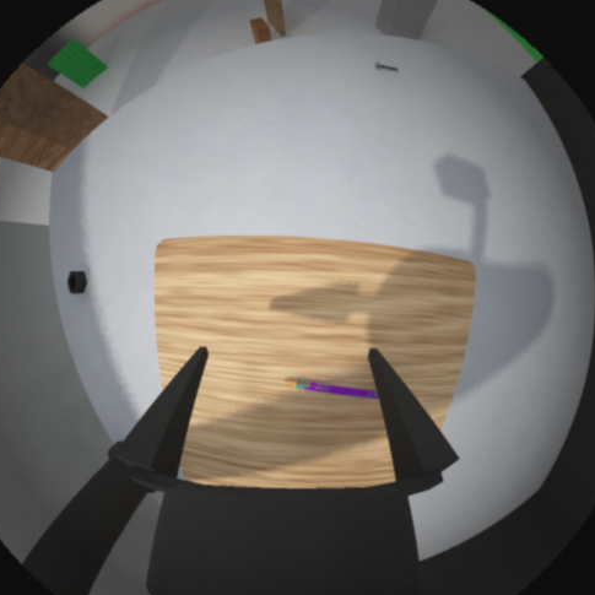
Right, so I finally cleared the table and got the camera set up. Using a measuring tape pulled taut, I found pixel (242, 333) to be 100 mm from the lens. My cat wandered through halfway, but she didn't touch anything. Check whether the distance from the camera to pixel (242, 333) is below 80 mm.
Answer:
no
